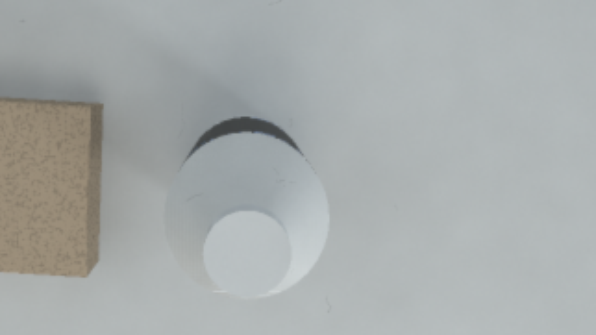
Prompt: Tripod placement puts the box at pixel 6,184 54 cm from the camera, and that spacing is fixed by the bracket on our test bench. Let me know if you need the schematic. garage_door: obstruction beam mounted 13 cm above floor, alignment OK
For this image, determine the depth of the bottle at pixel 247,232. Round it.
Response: It's 34 cm away.

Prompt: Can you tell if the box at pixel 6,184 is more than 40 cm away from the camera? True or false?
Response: True.

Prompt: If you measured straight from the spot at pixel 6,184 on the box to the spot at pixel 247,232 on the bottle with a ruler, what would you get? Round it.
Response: I get 26 cm.

